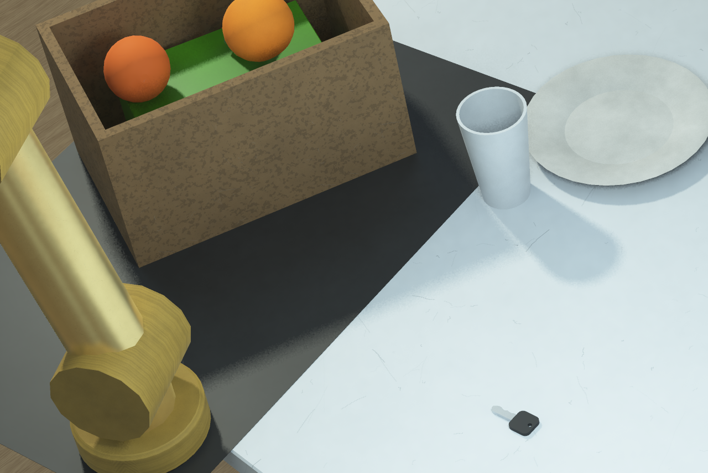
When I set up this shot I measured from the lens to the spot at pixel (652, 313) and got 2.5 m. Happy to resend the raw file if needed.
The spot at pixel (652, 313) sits 2.5 m from the camera.
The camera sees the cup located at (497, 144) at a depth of 2.6 m.
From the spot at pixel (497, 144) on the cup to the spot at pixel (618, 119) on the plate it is 0.2 m.
